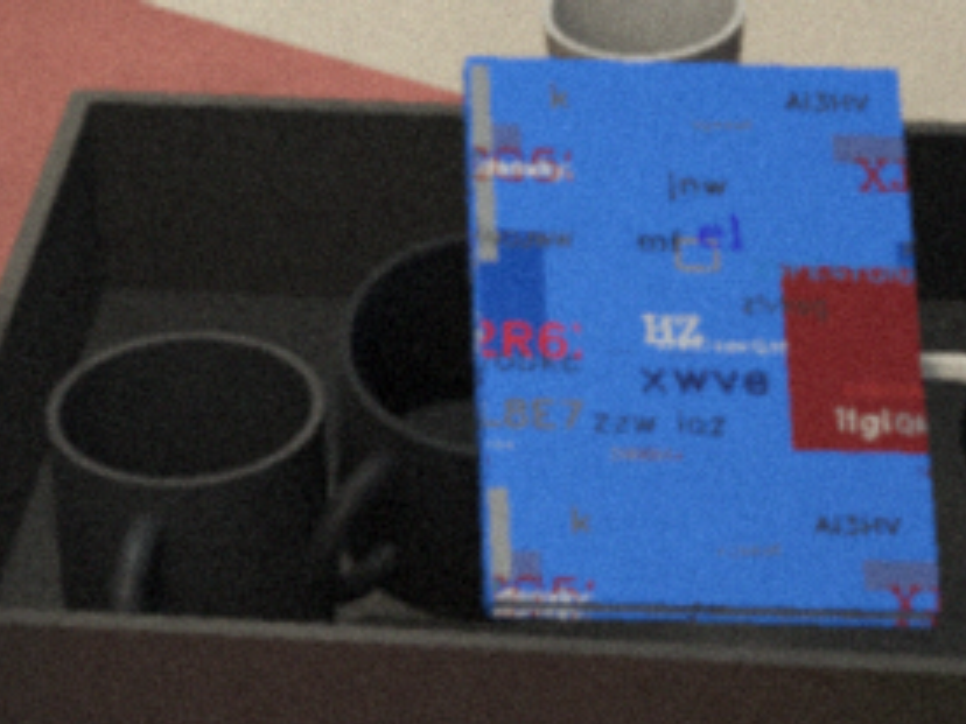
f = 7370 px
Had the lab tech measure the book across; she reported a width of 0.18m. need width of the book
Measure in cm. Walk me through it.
Real size = 18.0 cm (given)
No estimate is needed, so the answer is 18.0 cm.
